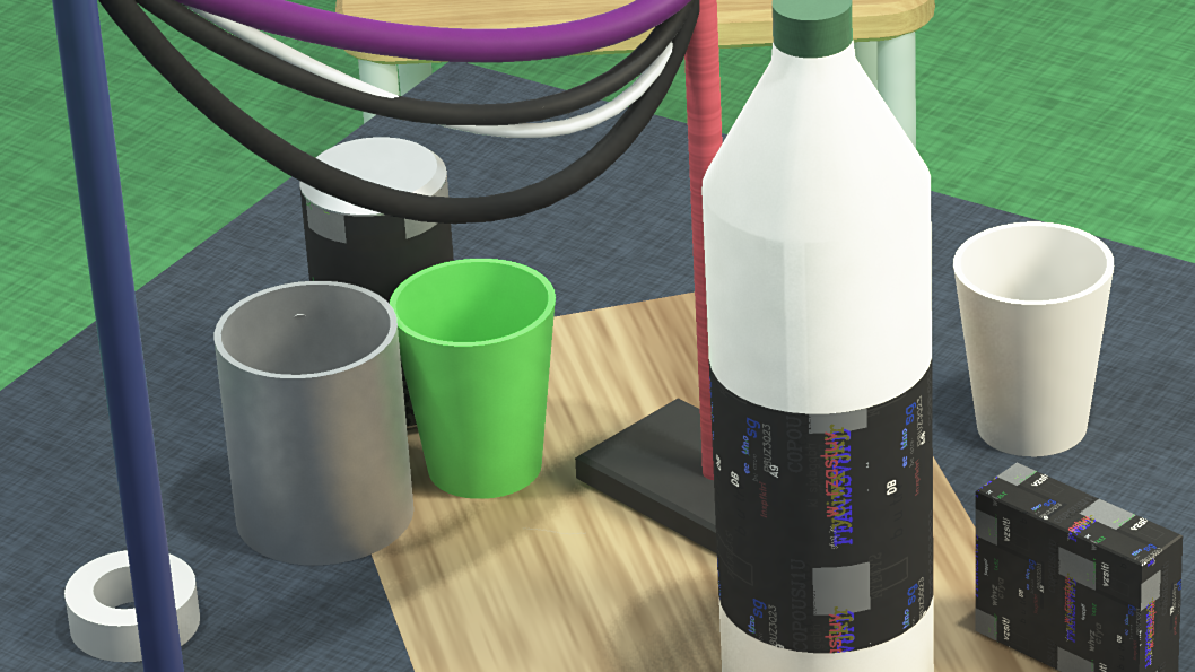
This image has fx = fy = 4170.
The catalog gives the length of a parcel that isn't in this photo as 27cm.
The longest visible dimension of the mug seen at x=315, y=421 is 12cm.
